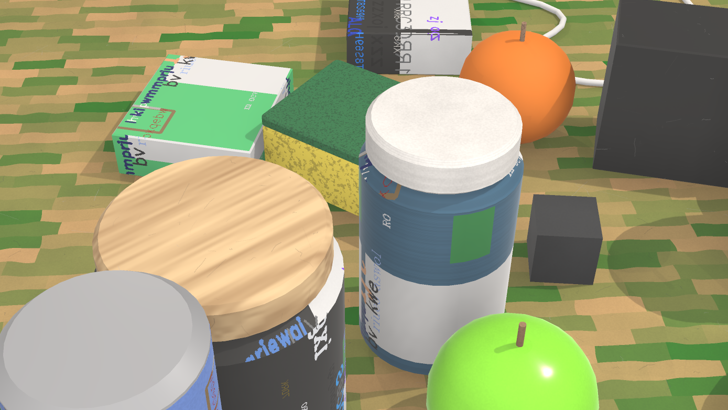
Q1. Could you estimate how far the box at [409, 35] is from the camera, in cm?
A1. 55.7

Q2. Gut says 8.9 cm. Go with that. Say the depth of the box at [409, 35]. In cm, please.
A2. 55.7

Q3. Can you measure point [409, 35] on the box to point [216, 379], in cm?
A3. 34.3

